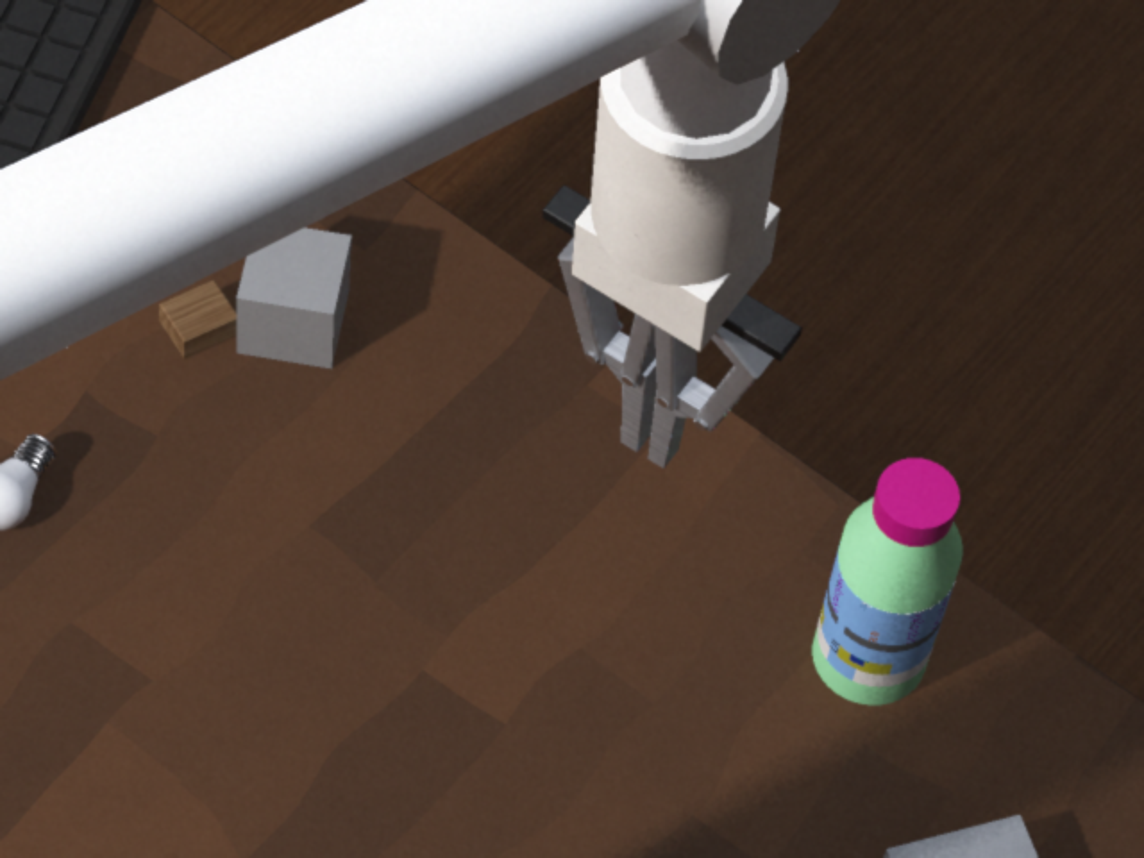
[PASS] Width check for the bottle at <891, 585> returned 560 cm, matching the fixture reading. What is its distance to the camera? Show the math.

560 cm can't be right, so I'll go by the picture.
True size ≈ 4.3 cm
Endpoints: (835, 565), (947, 597)
Size in the image = sqrt((947 - 835)^2 + (597 - 565)^2) = 116 px
Focal length ≈ 3540 px
Distance from the camera = focal length * true size / size in the image = 3540 * 4.3 / 116 = 131.2 cm
